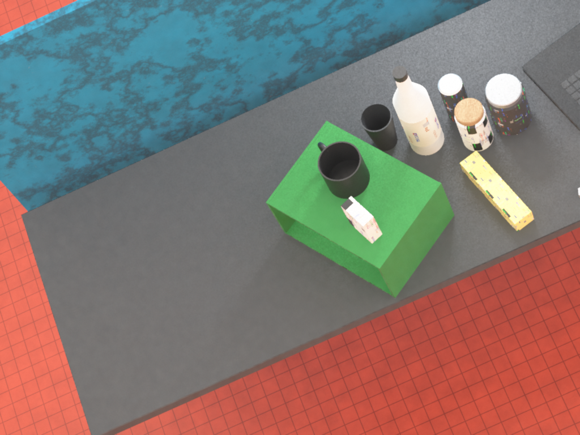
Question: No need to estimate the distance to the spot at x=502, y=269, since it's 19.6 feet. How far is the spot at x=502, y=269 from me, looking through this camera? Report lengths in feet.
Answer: 19.6

